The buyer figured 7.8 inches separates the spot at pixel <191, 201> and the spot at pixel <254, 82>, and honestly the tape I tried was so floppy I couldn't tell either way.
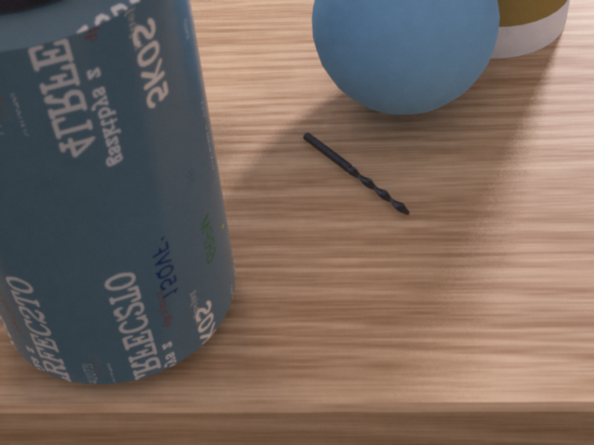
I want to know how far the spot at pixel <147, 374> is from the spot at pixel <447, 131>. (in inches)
approx. 5.7 inches
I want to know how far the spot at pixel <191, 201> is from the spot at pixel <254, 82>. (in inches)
approx. 5.5 inches
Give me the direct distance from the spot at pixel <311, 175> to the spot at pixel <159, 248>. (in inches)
approx. 4.1 inches
